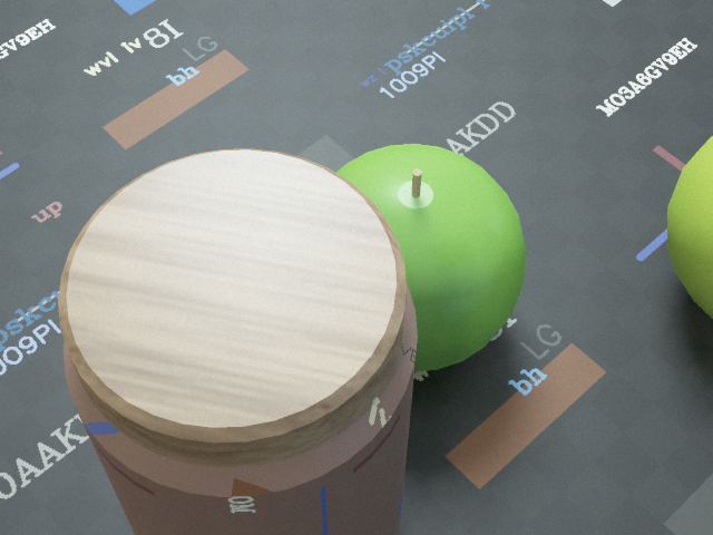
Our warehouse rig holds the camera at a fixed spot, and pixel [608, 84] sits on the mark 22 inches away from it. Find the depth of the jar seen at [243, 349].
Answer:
The depth is 11 inches.
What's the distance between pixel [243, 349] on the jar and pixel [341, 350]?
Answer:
1 inch
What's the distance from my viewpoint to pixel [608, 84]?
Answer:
The depth is 22 inches.
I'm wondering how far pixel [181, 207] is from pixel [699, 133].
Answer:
13 inches
